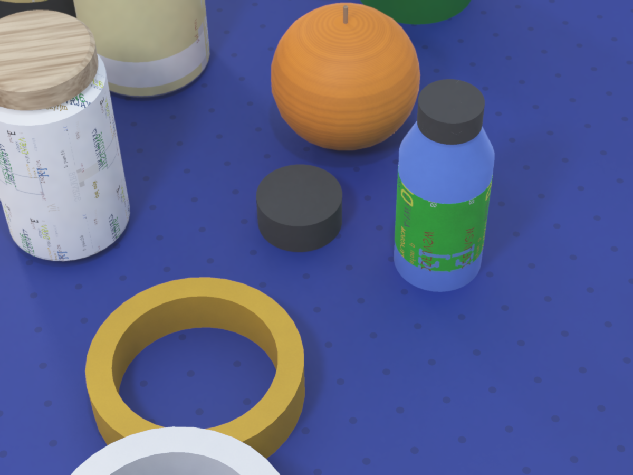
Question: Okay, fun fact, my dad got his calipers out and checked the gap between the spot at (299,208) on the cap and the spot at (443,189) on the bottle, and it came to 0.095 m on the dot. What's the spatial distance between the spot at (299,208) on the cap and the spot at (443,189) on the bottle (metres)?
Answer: 0.095

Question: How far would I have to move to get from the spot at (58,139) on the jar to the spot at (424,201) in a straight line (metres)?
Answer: 0.173

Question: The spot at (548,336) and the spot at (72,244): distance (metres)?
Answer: 0.242

